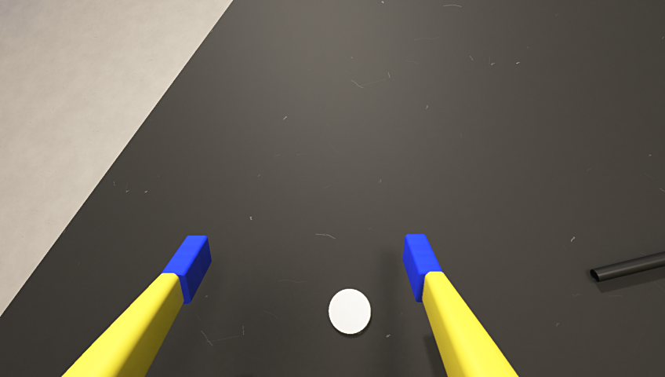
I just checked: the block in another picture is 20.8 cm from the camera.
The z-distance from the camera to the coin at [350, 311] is 16.9 cm.
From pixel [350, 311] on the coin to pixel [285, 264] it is 4.2 cm.
